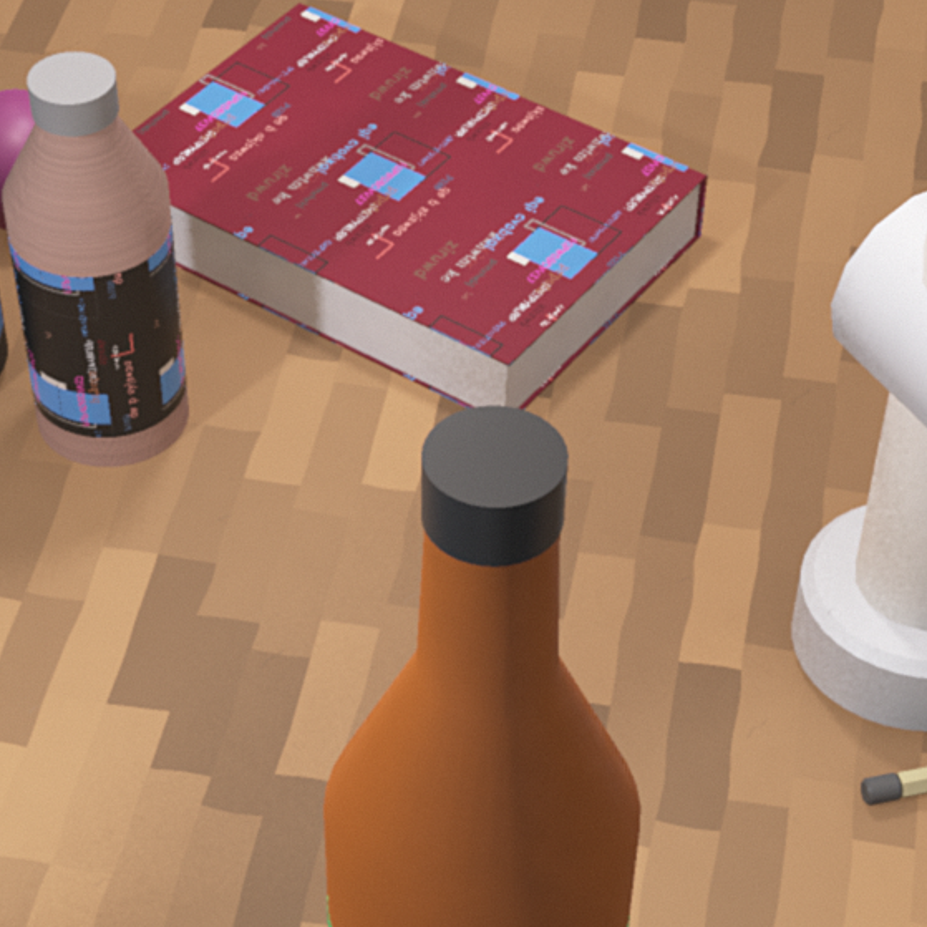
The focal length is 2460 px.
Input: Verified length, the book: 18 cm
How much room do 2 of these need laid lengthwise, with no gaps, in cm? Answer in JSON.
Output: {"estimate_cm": 36}
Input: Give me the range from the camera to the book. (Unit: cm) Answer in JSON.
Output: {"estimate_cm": 82.7}
